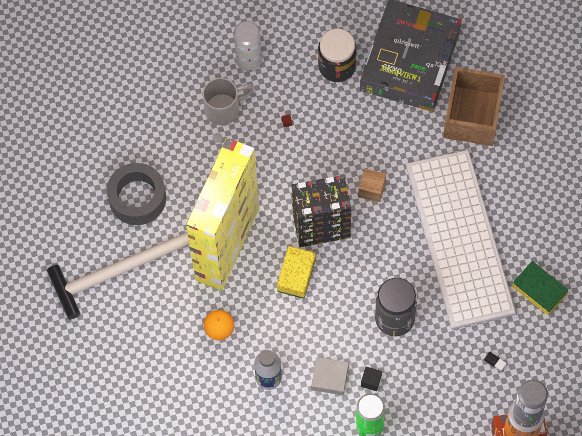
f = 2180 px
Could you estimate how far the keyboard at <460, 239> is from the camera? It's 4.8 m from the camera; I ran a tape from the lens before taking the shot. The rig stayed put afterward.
4.8 m

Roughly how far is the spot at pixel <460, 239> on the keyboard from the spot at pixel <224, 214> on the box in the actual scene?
roughly 0.61 m

